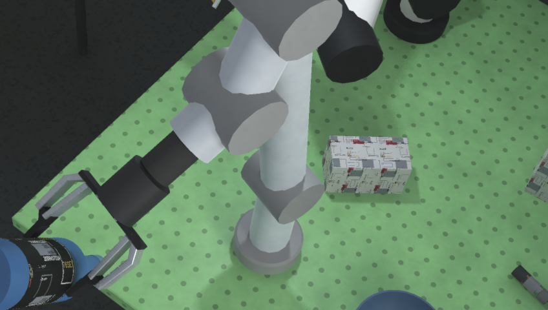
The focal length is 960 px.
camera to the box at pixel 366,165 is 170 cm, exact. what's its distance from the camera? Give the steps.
Distance from the camera ≈ 170.0 cm (your figure)
No estimate is needed, so the answer is 170.0 cm.
